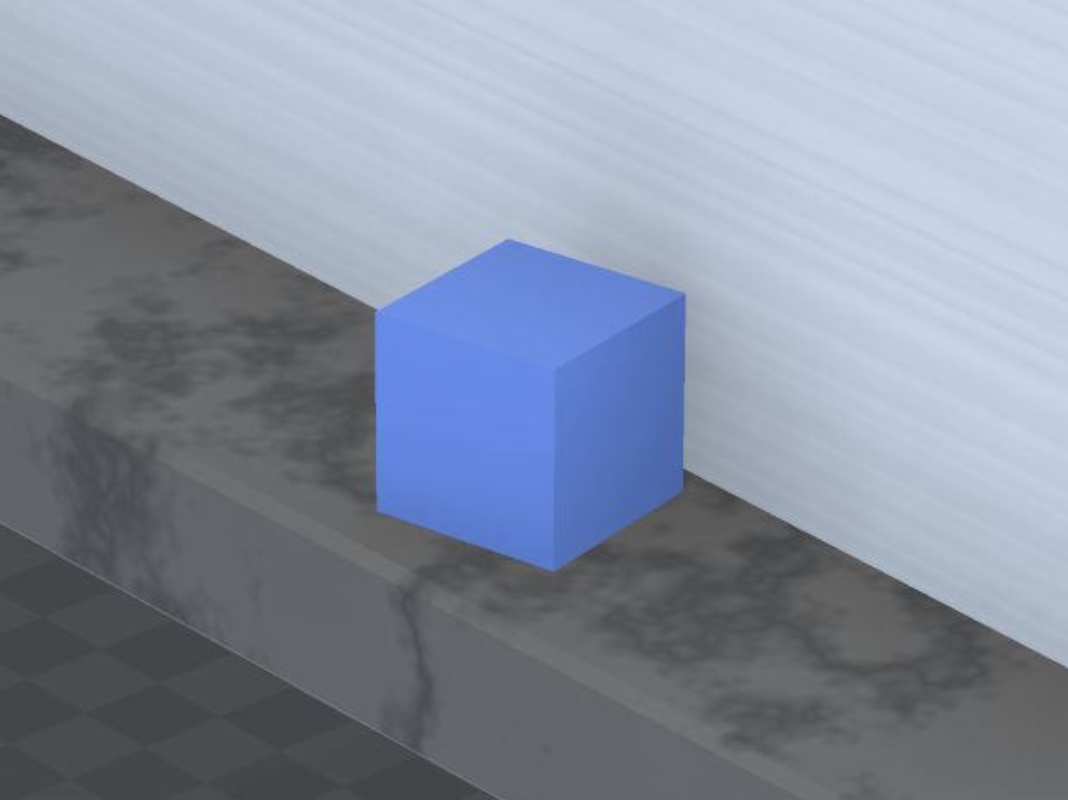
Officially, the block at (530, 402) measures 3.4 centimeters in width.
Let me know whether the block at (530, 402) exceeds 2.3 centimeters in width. yes
